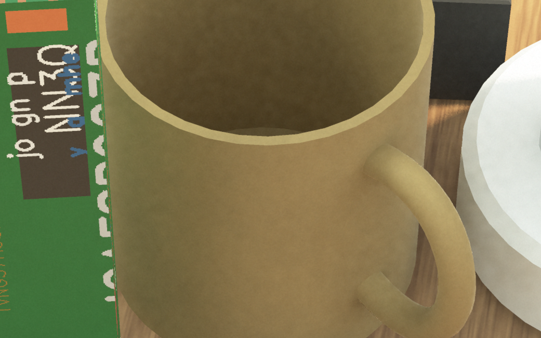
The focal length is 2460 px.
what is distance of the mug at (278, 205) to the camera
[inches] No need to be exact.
25
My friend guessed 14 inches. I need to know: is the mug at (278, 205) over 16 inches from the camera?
Yes.
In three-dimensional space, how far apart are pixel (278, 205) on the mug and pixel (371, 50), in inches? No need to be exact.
3
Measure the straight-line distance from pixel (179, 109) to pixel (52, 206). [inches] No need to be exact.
6
